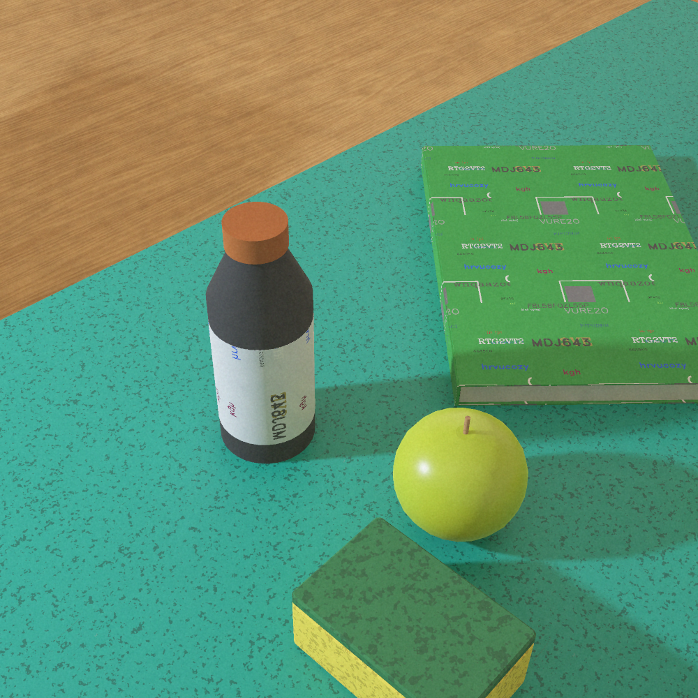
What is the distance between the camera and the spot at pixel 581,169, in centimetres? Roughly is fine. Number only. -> 71
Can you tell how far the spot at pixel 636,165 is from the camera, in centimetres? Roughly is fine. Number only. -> 71
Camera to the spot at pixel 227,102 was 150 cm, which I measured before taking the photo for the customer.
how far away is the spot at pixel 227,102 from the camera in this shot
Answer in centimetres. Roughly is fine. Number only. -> 150
